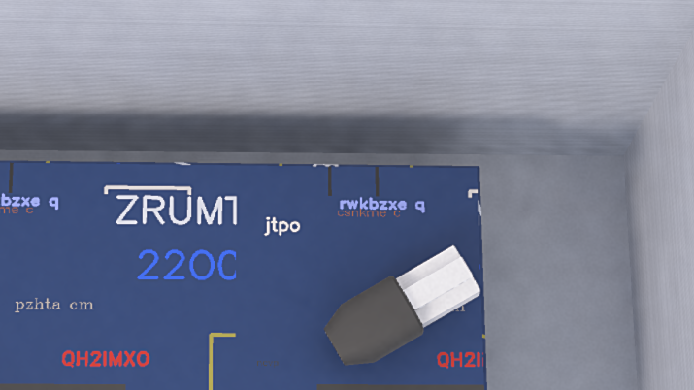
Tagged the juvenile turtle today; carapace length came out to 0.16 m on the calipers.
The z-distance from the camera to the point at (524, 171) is 0.53 m.
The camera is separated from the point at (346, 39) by 0.46 m.
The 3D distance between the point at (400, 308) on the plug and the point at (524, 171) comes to 0.08 m.
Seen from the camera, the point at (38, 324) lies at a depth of 0.47 m.
